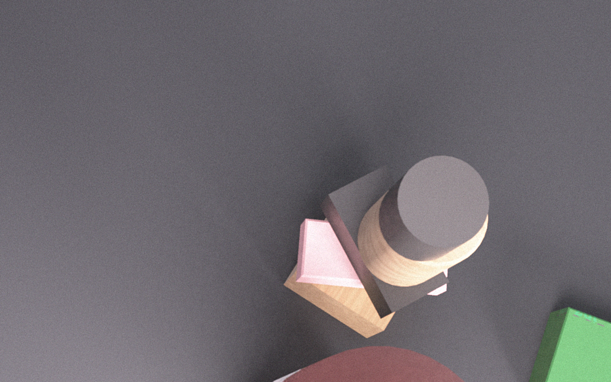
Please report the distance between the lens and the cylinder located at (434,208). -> 53.6 centimeters
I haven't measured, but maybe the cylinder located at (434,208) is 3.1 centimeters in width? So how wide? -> 3.4 centimeters
